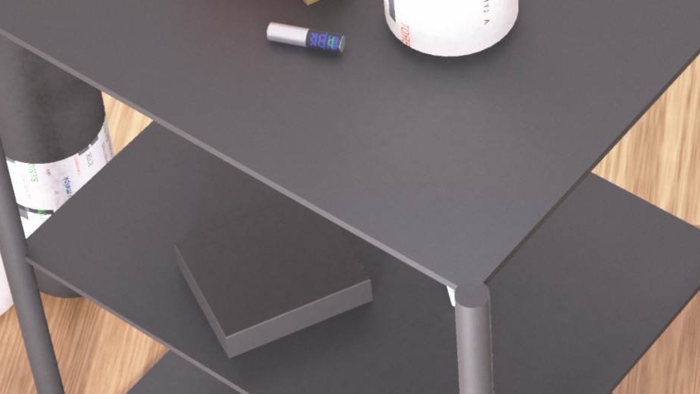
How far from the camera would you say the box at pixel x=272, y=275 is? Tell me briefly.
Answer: Close to 165 centimetres.
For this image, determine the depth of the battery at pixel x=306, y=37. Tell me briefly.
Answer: 148 centimetres from the camera.
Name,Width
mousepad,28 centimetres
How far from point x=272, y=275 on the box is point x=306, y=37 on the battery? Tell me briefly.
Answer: About 22 centimetres apart.
